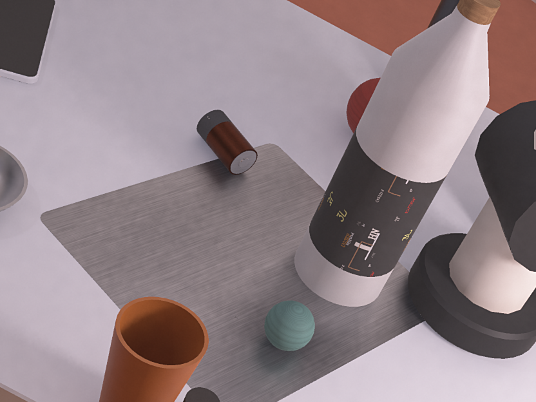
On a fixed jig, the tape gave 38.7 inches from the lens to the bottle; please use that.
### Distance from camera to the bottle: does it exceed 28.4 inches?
yep

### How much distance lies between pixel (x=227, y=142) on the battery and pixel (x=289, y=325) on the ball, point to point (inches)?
approx. 10.1 inches

